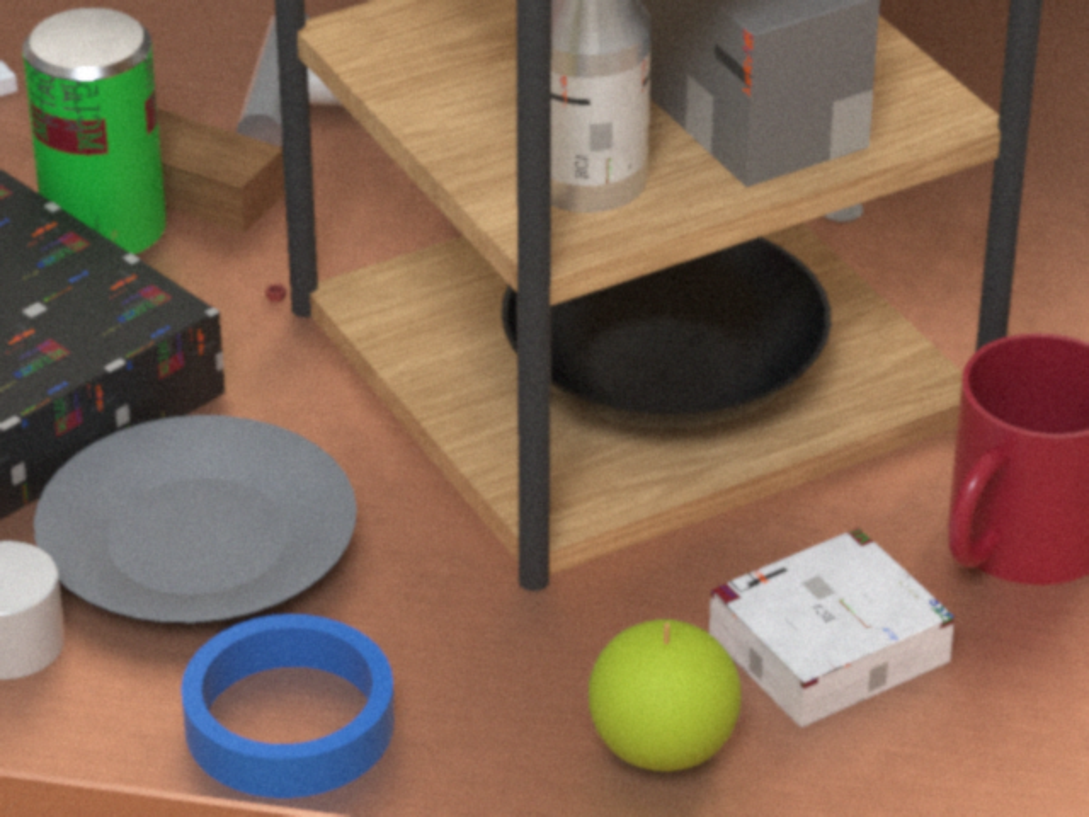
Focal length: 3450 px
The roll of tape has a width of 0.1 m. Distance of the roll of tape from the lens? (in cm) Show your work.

Physical size = 10.0 cm (as stated)
Edges: (184, 712), (391, 700)
Size in pixels = sqrt((391 - 184)**2 + (712 - 700)**2) = 207 px
Distance from the camera = focal length * physical size / size in pixels = 3450 * 10.0 / 207 = 166.7 cm
